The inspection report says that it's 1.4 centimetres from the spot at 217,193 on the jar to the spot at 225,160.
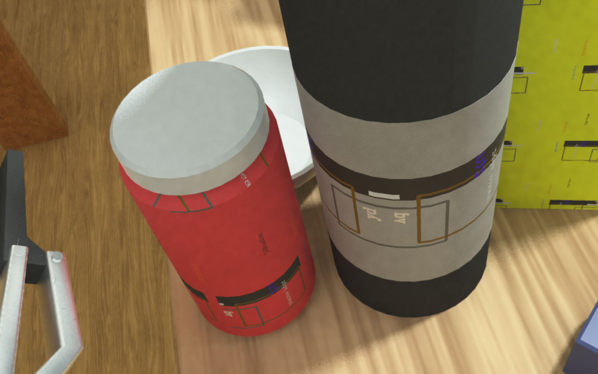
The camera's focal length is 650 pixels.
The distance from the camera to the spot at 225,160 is 20.6 centimetres.
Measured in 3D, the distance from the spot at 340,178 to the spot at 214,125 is 4.7 centimetres.
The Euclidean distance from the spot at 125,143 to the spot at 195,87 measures 3.1 centimetres.
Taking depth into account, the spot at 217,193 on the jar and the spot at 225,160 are 1.4 centimetres apart.
